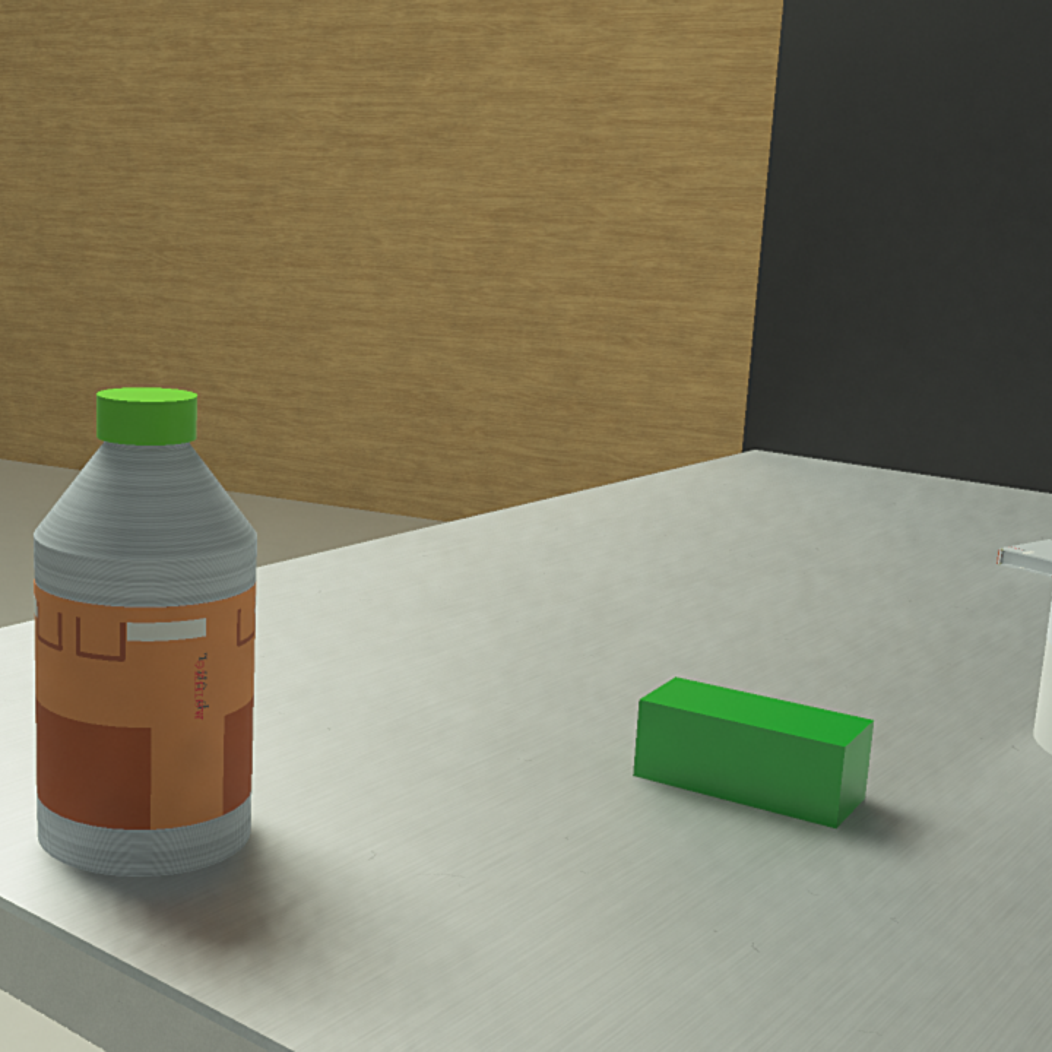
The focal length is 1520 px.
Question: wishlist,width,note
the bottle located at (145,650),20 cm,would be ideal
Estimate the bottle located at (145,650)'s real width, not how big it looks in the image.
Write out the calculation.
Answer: Depth ≈ 45.6 cm
Edges: (35, 631), (254, 631)
Size in pixels = 254 - 35 = 219 px
Actual size = depth · size in pixels / focal length = 45.6 · 219 / 1520 = 6.6 cm
